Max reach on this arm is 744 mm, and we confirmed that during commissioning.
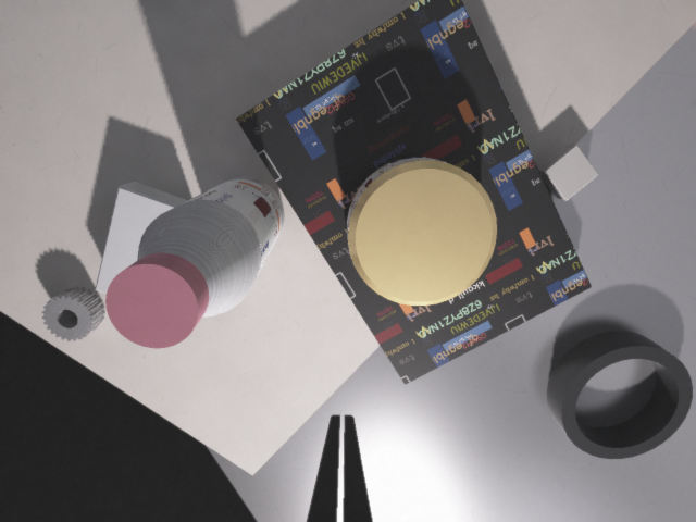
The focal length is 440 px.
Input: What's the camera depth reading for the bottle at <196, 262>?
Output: Approximately 161 mm.
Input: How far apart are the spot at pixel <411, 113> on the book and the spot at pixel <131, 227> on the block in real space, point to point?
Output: Roughly 186 mm in a straight line.
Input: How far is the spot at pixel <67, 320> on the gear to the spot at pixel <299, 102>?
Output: I get 220 mm.
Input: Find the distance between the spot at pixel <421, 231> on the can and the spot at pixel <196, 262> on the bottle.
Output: Just about 130 mm.
